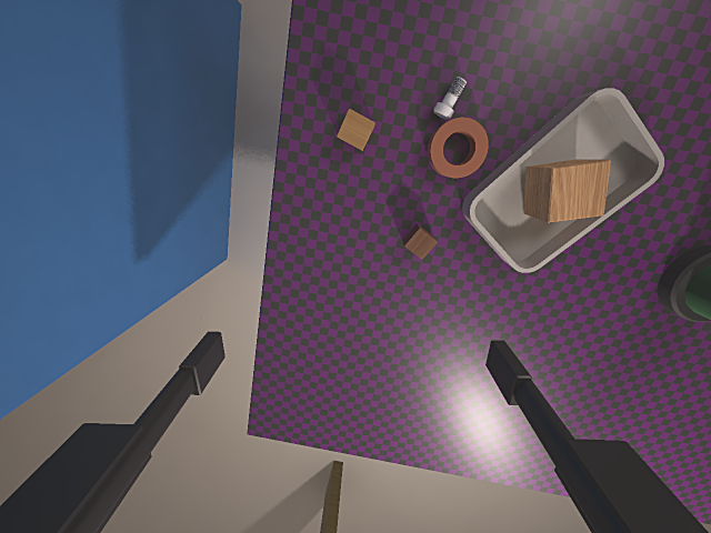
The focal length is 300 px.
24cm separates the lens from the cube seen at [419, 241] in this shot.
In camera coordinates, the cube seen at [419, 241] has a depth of 24cm.
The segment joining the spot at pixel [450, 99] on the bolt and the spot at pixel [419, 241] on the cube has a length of 10.4cm.
